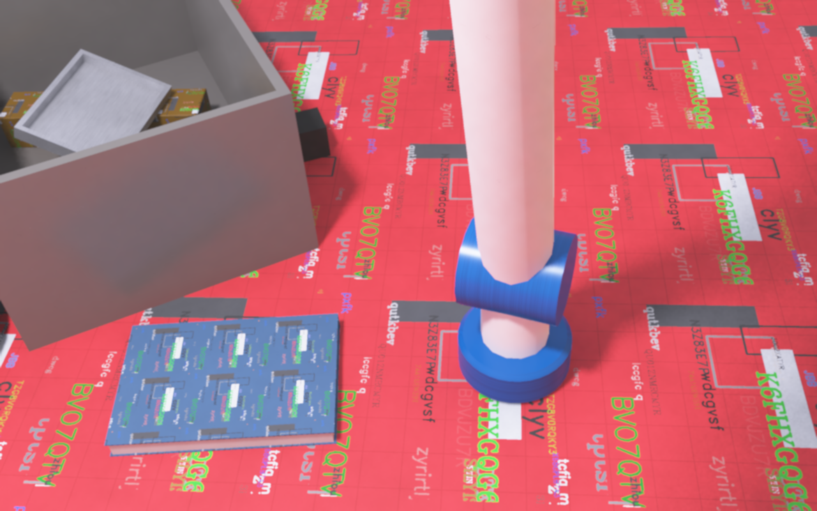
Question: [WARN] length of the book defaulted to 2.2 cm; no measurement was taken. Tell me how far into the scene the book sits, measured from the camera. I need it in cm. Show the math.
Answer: True size ~ 17.2 cm
Edges: (117, 391), (337, 378)
Apparent size = sqrt((337 - 117)**2 + (391 - 378)**2) = 220 px
Focal length ~ 930 px
Distance = focal length * true size / apparent size = 930 * 17.2 / 220 = 72.7 cm
